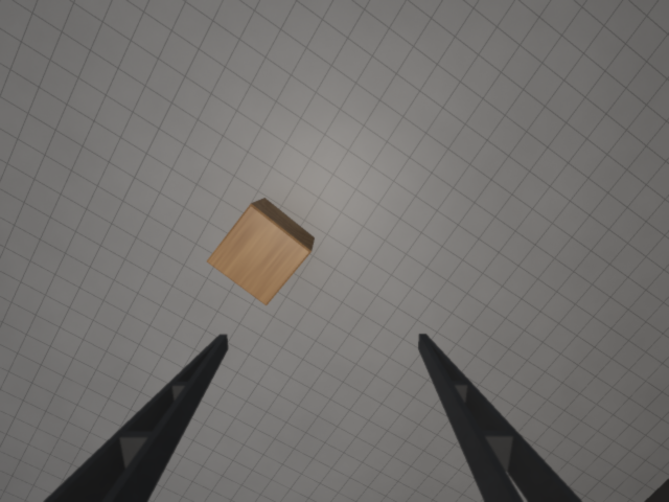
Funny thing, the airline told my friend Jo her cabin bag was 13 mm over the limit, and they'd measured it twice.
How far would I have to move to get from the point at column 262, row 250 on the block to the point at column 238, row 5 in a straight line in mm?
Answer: 156
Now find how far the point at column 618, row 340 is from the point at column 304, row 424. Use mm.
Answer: 266
